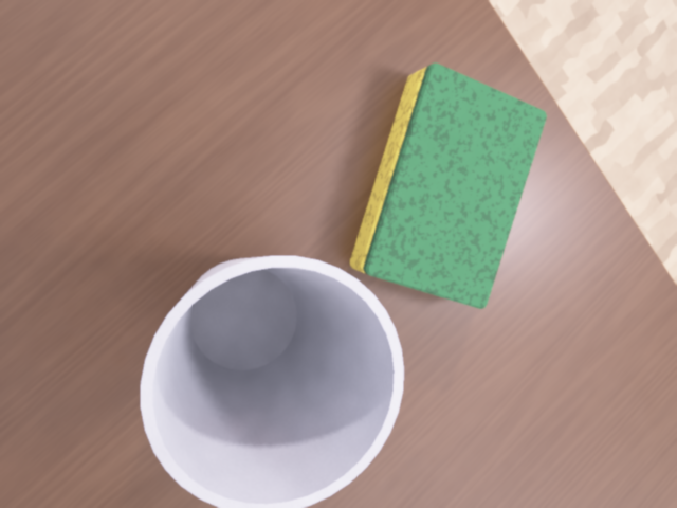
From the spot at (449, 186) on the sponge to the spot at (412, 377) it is 3.8 inches.
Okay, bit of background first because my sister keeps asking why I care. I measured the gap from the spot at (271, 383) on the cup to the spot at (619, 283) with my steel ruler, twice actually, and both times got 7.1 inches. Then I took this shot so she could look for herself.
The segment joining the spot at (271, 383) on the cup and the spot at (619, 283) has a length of 7.1 inches.
